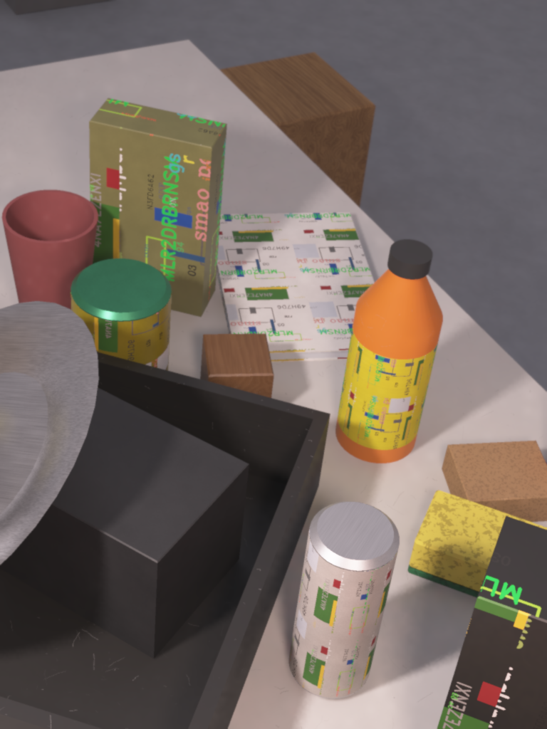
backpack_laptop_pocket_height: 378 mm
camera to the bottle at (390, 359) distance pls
881 mm
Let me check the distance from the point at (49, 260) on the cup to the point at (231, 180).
321 mm
